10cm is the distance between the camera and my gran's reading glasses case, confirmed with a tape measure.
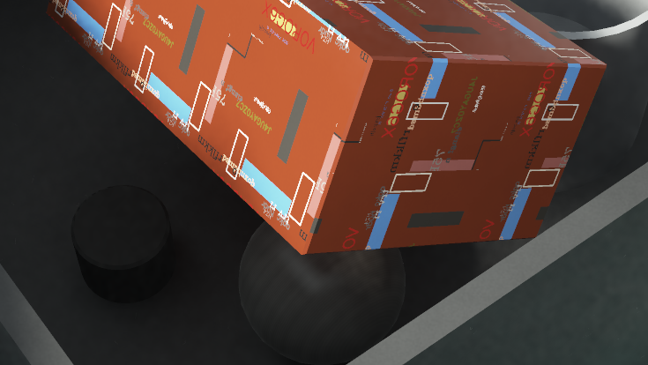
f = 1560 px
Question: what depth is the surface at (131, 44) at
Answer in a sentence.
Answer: The range from the camera to the surface at (131, 44) is 49.1cm.

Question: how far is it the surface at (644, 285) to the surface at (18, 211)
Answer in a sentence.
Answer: Measured in 3D, the distance from the surface at (644, 285) to the surface at (18, 211) is 24.6cm.

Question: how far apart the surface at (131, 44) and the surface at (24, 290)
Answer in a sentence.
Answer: A string stretched from the surface at (131, 44) to the surface at (24, 290) would measure 11.8cm.

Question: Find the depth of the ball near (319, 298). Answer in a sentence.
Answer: The ball near (319, 298) is at a depth of 50.3cm.

